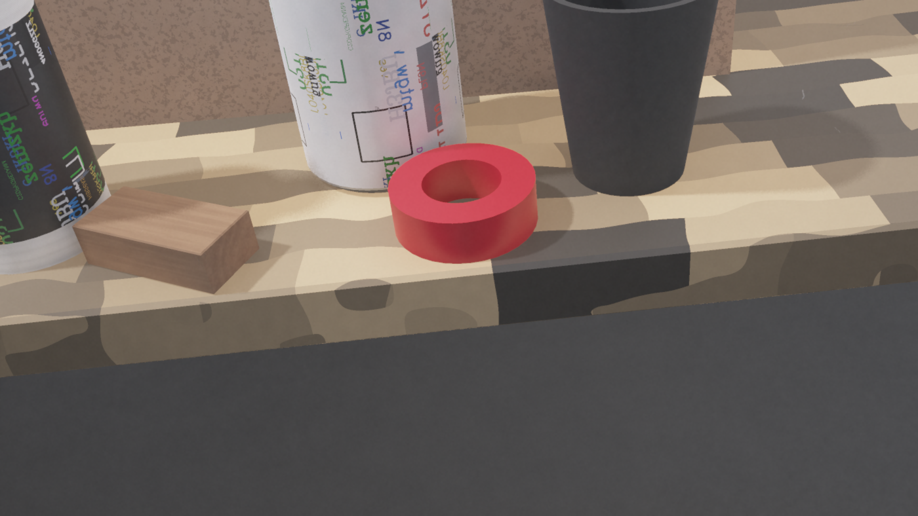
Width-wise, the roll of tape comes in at 6 cm.
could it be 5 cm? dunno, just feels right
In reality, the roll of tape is 6 cm wide.
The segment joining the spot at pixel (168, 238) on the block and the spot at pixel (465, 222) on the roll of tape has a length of 11 cm.
